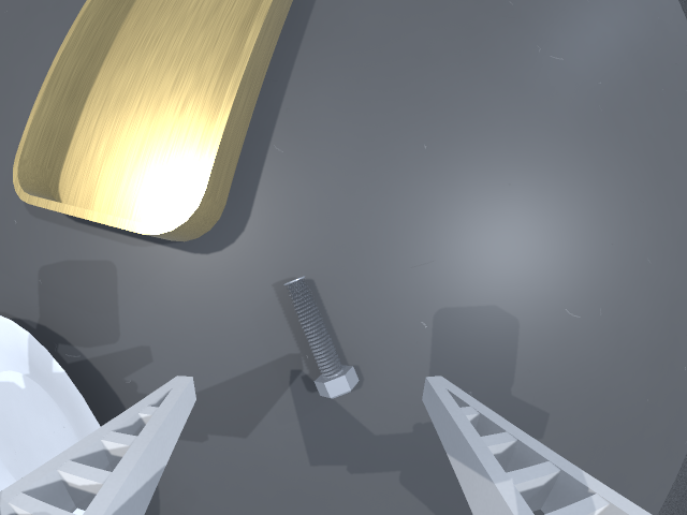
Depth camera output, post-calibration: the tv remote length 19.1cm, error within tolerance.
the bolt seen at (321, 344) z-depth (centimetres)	14.1
